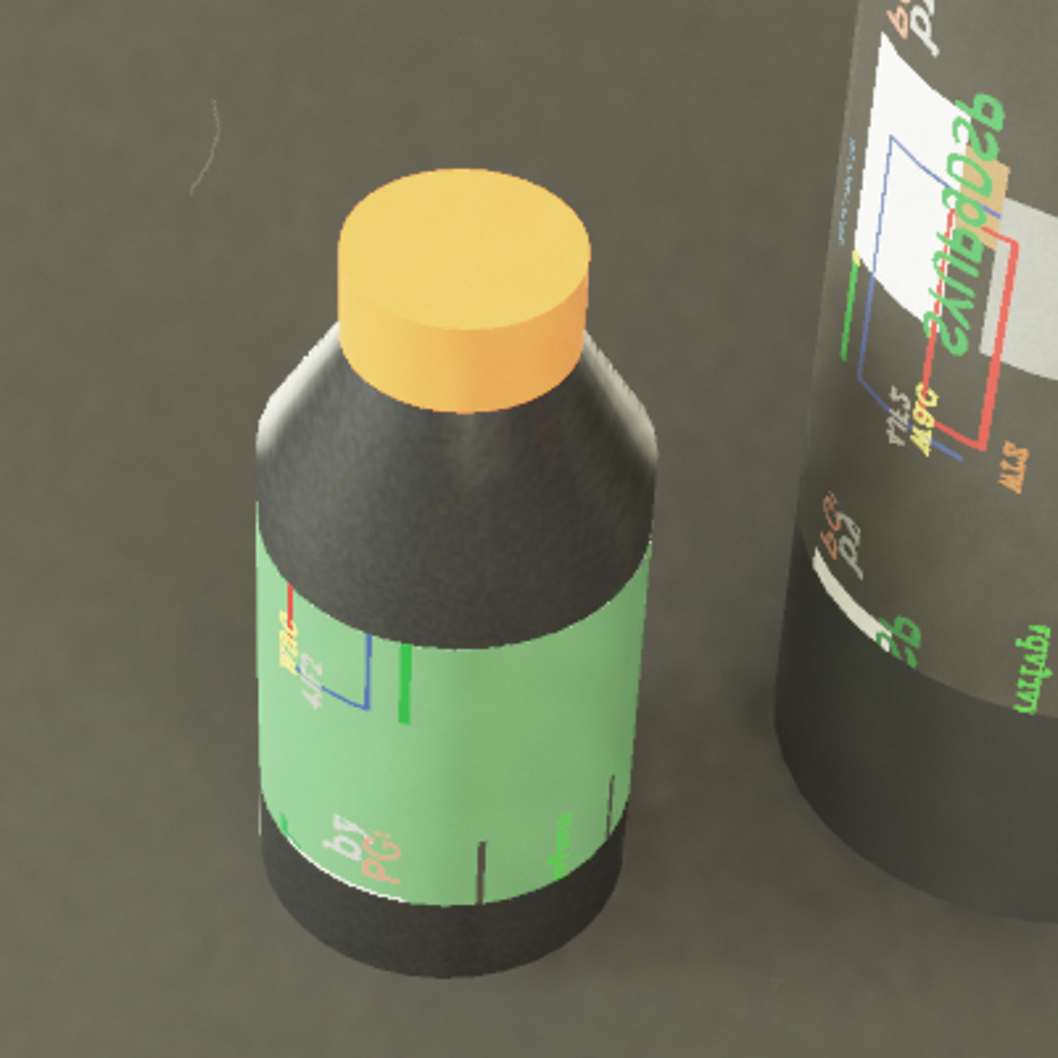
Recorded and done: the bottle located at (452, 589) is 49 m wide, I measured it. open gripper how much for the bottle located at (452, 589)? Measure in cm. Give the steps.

49 m can't be right, so I'll go by the picture.
Depth: about 49.0 cm
Opposite edges: (257, 573), (647, 573)
Size in the image = 647 - 257 = 390 px
Focal length: about 3900 px
Real size = depth * size in the image / focal length = 49.0 * 390 / 3900 = 4.9 cm
